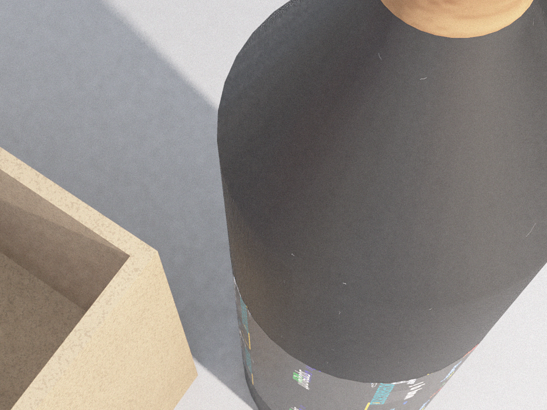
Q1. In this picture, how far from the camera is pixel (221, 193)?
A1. Around 46.9 cm

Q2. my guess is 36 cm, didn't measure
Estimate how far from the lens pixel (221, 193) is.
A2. Around 46.9 cm

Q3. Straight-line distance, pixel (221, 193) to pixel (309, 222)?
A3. Around 27.1 cm

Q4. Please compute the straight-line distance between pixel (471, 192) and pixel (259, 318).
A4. Around 10.7 cm

